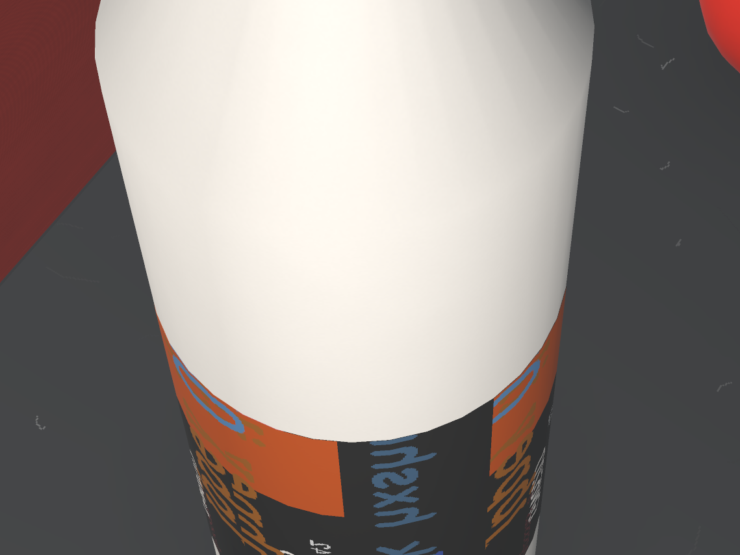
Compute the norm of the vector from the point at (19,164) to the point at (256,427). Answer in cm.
92 centimeters
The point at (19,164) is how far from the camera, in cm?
129 centimeters
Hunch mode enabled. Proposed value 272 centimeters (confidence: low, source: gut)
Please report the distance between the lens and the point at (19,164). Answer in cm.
129 centimeters
